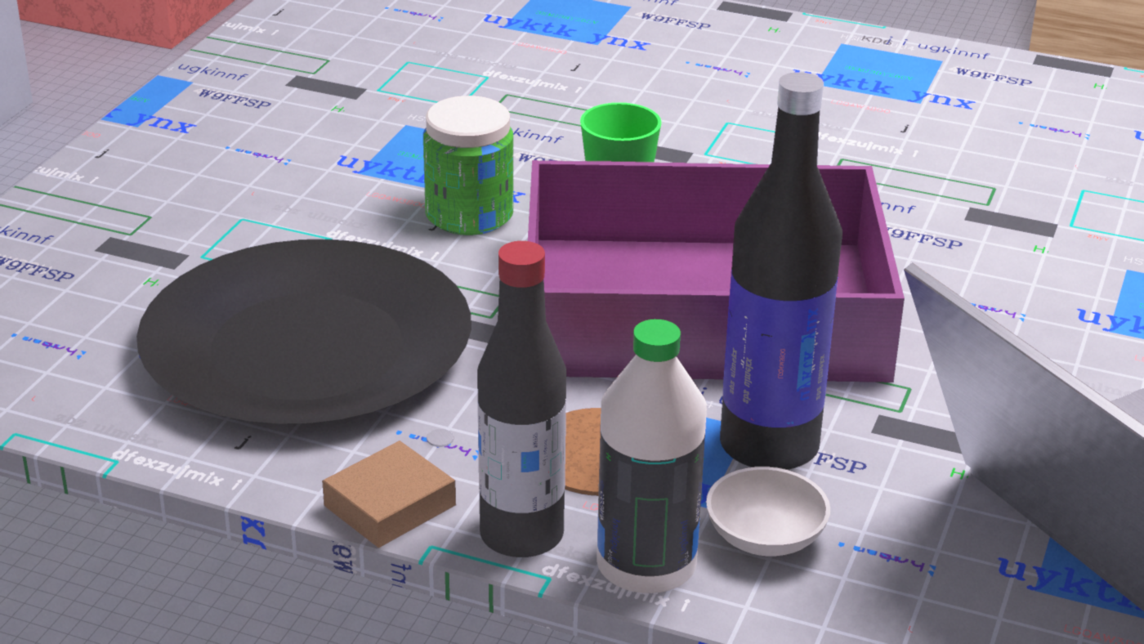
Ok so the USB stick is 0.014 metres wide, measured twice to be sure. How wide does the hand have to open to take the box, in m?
~0.08 metres.
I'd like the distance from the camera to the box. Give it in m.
~1.37 metres.
